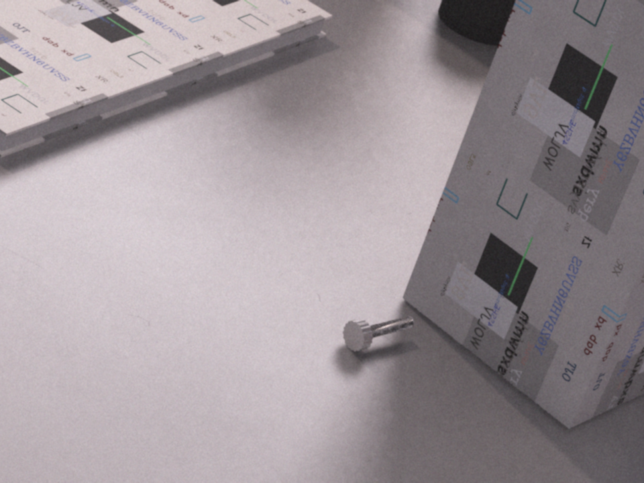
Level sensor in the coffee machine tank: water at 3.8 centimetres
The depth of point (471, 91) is 82 centimetres.
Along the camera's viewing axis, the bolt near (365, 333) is 64.1 centimetres out.
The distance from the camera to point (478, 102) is 64 centimetres.
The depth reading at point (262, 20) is 79.7 centimetres.
